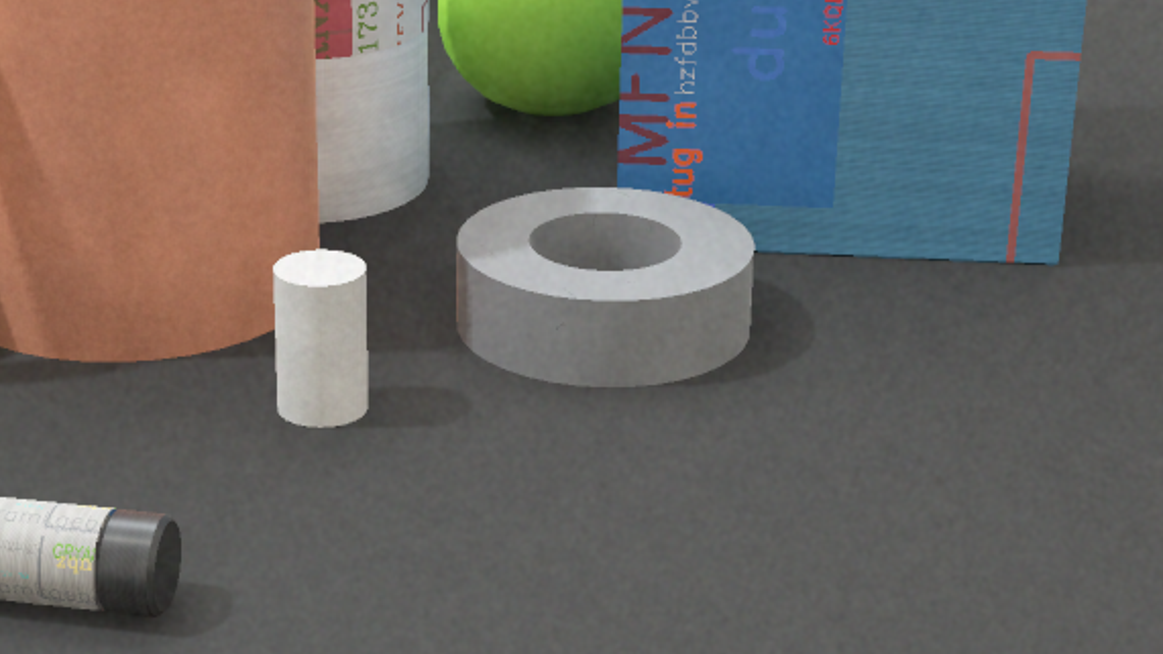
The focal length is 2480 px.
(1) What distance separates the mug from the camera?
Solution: Depth: 48.3 cm.
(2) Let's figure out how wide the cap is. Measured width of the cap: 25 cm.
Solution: It looks closer to 1.7 cm, so I'd double-check that 25 cm.
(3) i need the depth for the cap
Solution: The depth is 47.4 cm.
